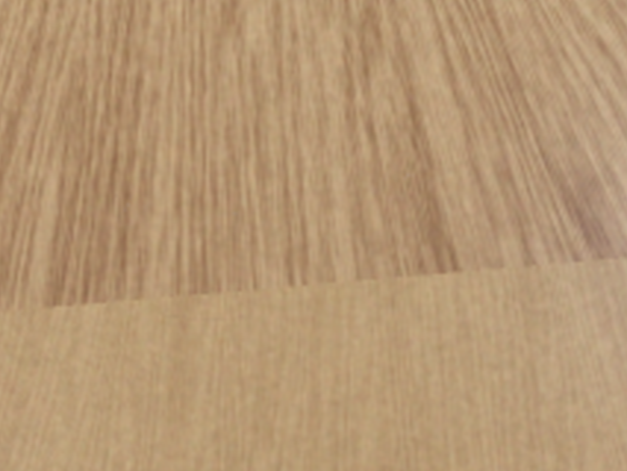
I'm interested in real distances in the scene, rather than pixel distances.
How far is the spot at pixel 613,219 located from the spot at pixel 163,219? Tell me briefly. Around 170 millimetres.
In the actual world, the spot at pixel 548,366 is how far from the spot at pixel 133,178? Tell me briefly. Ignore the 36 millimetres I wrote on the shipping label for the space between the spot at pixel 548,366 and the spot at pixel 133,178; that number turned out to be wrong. Just about 192 millimetres.
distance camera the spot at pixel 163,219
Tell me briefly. Approximately 437 millimetres.
